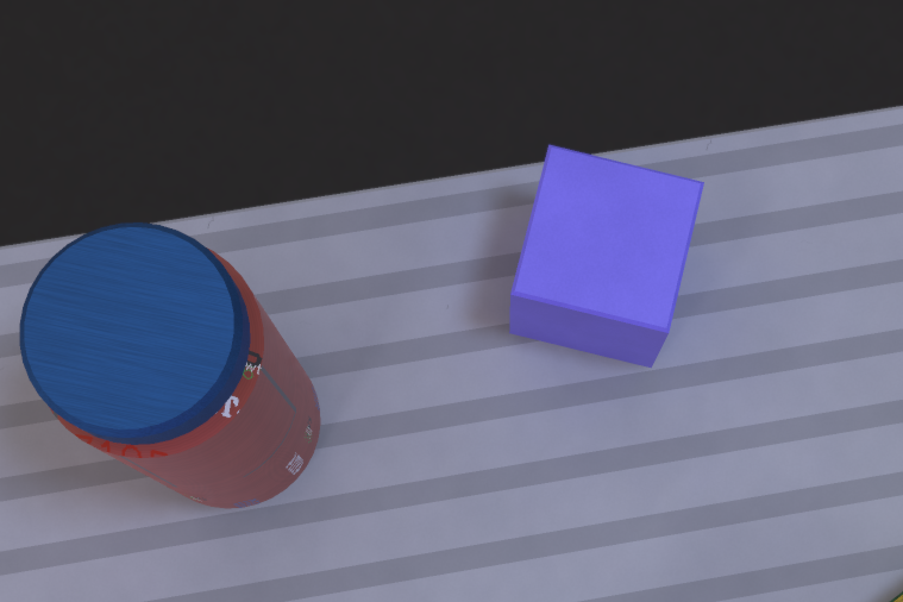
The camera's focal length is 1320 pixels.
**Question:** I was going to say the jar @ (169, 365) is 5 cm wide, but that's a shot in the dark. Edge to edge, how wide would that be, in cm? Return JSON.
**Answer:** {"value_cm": 6}

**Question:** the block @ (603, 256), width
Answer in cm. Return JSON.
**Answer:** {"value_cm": 6}

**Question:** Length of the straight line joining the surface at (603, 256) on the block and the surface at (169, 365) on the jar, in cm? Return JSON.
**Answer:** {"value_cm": 17}

